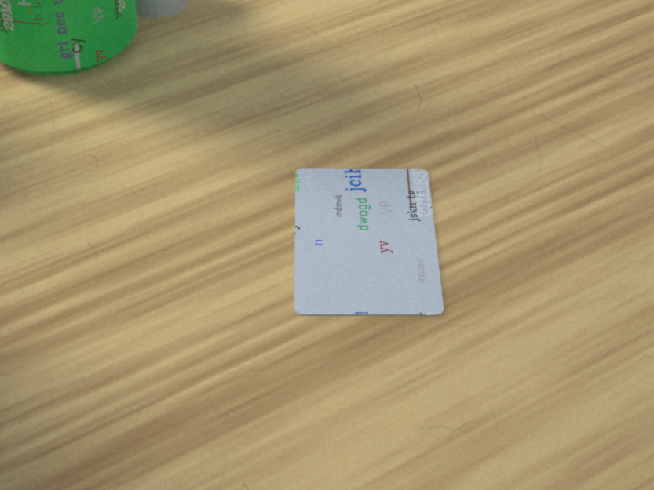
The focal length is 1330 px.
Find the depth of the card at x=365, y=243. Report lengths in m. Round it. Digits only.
0.51

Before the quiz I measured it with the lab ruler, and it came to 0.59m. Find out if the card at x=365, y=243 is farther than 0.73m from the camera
No

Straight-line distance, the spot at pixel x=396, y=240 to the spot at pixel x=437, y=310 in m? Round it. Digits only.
0.05

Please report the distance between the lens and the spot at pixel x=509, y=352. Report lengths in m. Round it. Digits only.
0.54

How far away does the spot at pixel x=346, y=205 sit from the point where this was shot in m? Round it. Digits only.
0.61

